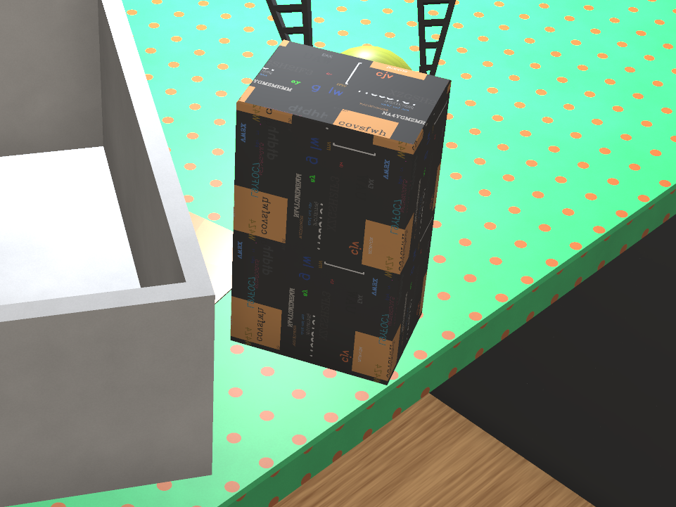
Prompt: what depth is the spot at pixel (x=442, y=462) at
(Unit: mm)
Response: About 2072 millimeters

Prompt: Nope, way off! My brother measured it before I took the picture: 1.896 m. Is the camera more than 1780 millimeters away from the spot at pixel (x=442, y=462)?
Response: Yes

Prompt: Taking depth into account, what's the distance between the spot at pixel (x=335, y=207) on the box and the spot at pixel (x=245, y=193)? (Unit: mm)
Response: About 45 millimeters

